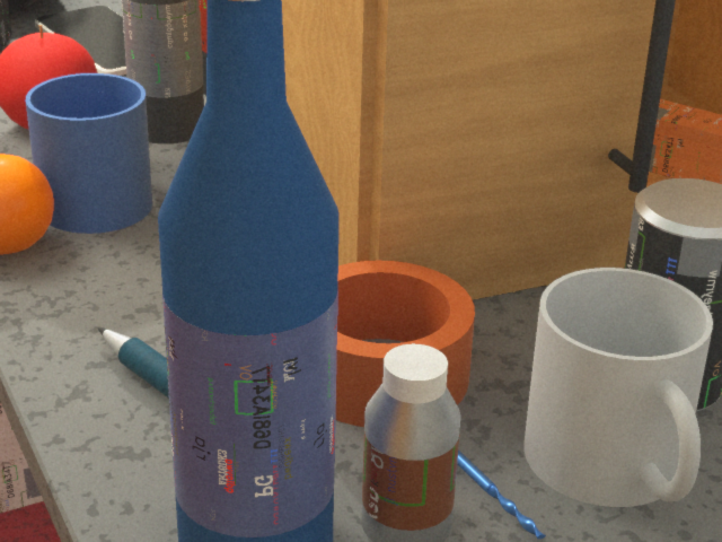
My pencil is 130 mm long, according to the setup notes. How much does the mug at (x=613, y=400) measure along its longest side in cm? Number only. 12.7
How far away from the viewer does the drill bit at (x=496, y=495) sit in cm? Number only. 66.9
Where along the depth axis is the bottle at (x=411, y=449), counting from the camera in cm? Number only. 60.5
